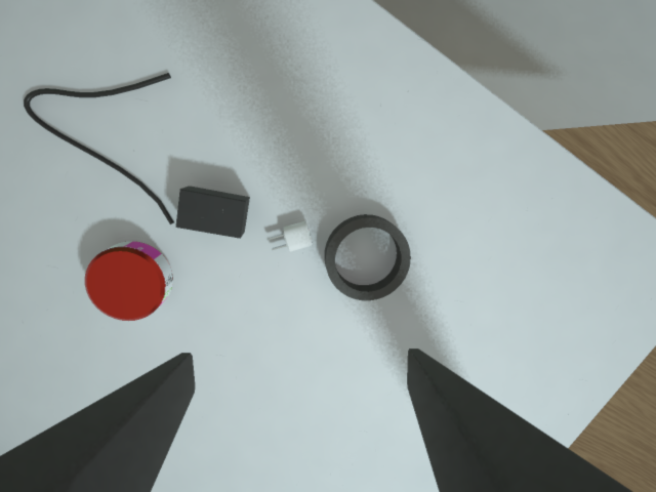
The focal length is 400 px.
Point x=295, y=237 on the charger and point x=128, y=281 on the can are 18.5 cm apart.
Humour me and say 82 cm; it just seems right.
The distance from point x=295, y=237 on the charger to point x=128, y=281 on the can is 18.5 cm.
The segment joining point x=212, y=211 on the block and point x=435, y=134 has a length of 25.9 cm.
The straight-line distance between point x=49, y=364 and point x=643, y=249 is 74.3 cm.
